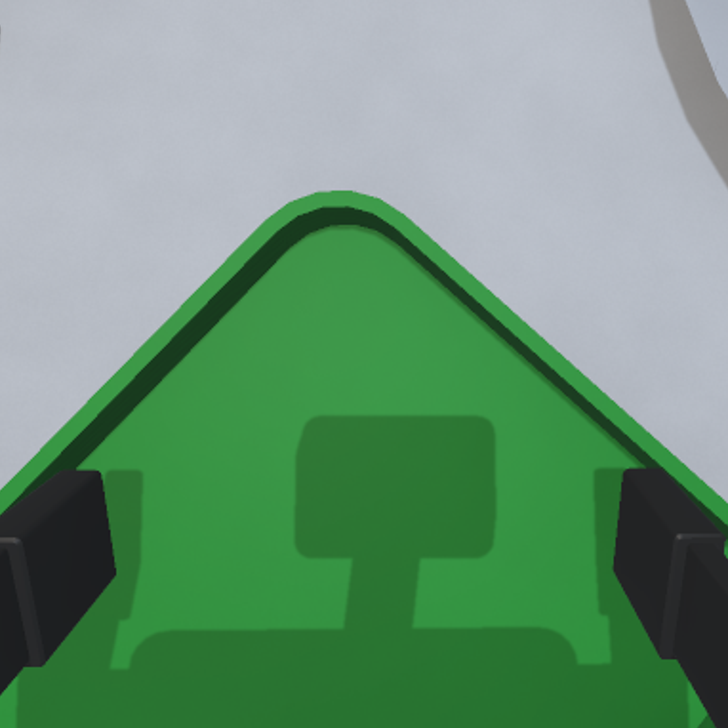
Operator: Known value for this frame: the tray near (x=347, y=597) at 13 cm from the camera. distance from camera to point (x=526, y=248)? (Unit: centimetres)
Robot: 13.3 cm
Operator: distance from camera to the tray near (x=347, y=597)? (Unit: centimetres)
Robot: 13 cm
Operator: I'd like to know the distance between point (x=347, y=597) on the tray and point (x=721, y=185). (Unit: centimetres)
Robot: 13.9 cm
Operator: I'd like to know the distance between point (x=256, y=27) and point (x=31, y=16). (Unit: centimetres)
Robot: 5.9 cm
